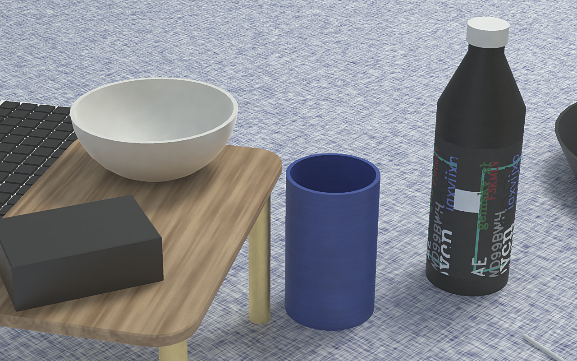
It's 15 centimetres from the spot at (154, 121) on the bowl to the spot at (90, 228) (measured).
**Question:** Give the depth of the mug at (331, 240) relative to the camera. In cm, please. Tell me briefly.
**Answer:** The camera is 68.2 cm from the mug at (331, 240).

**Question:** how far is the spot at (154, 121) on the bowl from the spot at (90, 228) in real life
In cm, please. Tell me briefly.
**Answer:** According to the information above, 15 cm.

